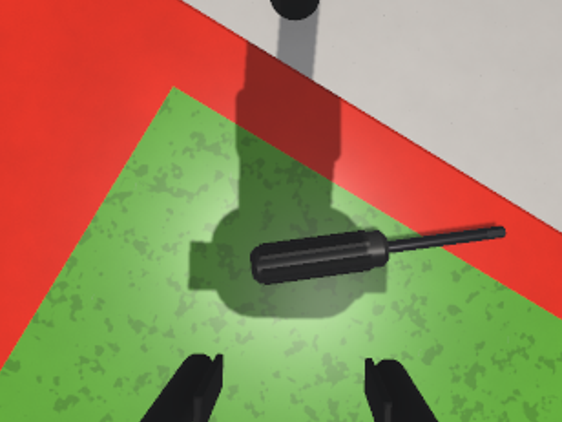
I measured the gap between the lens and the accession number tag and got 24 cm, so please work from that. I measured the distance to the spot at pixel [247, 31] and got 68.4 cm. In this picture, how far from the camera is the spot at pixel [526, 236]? 20.7 cm
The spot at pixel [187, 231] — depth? 20.6 cm
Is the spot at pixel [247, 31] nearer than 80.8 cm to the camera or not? yes
